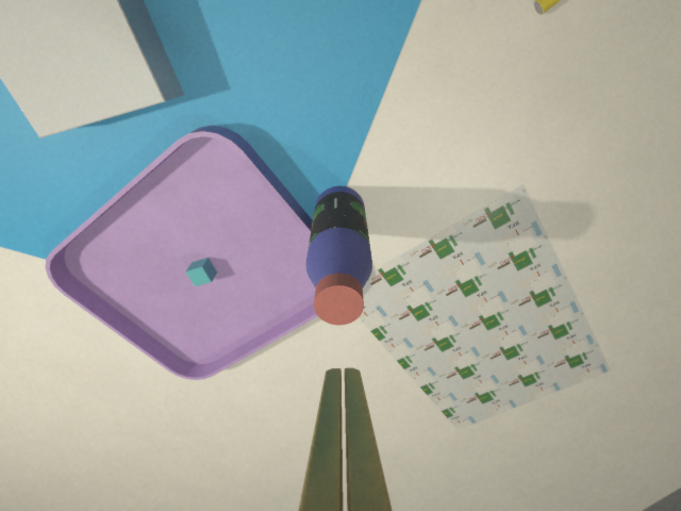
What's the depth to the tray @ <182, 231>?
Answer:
around 34.7 cm
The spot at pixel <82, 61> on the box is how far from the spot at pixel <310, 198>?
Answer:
around 18.9 cm
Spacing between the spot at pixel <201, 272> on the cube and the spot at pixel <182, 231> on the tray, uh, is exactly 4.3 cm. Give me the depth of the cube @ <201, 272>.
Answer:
around 34.6 cm
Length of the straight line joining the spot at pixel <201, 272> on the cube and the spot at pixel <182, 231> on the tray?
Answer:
4.3 cm
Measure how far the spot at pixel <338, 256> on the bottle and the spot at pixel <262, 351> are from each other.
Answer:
around 25.2 cm
